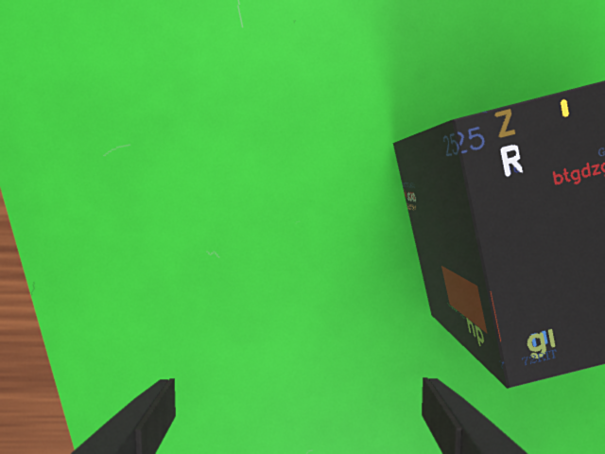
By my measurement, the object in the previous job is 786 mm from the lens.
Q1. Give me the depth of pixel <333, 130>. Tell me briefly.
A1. Along the camera's viewing axis, pixel <333, 130> is 231 mm out.

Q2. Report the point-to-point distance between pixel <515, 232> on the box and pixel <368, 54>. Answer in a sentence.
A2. The vector from pixel <515, 232> on the box to pixel <368, 54> has a length of 133 mm.

